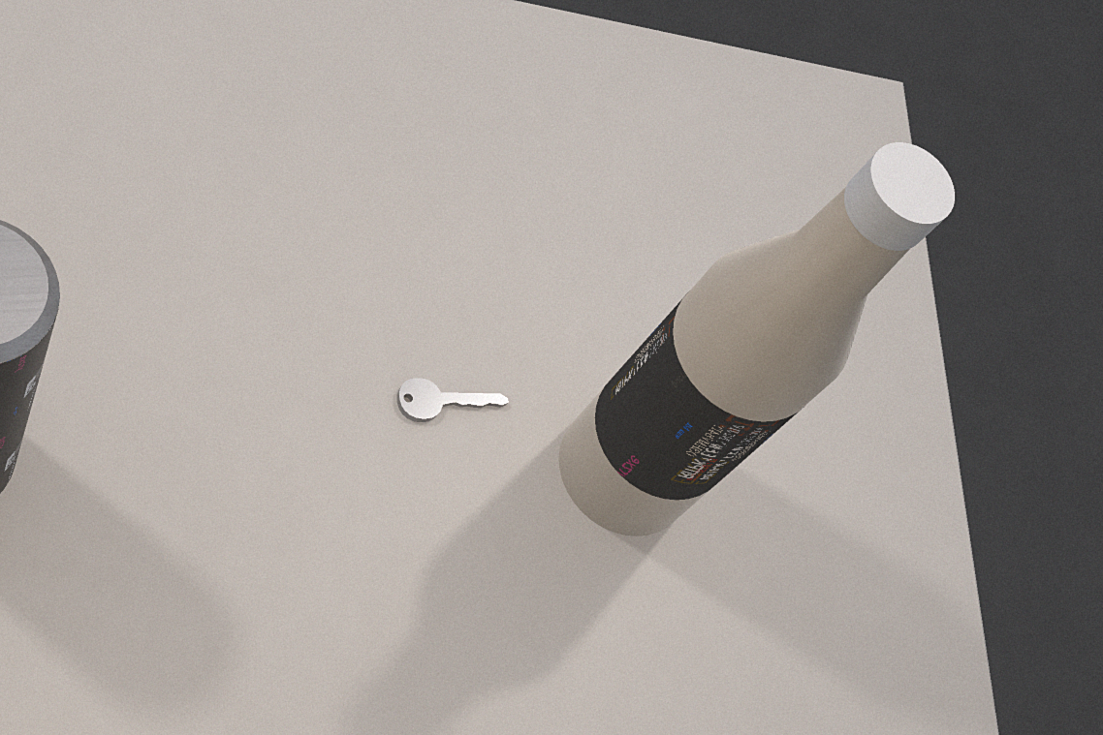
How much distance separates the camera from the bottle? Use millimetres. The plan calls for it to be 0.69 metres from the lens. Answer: 625
